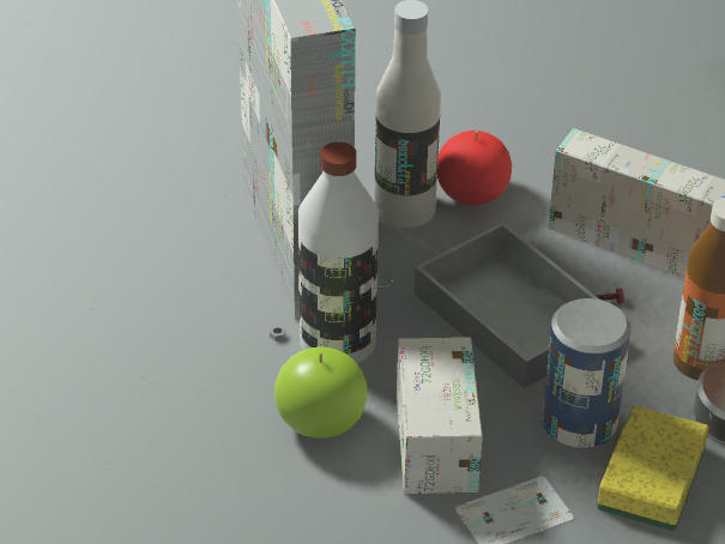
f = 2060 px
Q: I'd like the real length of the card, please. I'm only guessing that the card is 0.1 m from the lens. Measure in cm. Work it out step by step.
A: Distance ≈ 172.2 cm
Edge pixels: (469, 529), (559, 496)
Apparent size = √((559 - 469)² + (529 - 496)²) = 96 px
True size = distance × apparent size / focal length = 172.2 × 96 / 2060 = 8.0 cm
